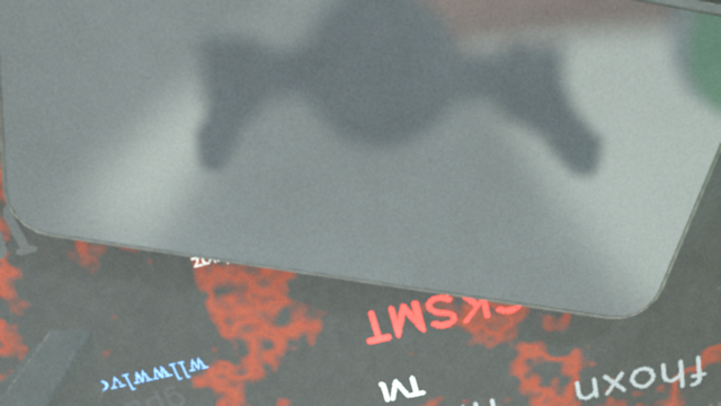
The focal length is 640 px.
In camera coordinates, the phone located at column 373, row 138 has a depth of 139 mm.
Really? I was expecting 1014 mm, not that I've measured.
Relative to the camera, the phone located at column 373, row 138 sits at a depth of 139 mm.
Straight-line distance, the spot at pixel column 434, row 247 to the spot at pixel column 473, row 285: 14 mm.
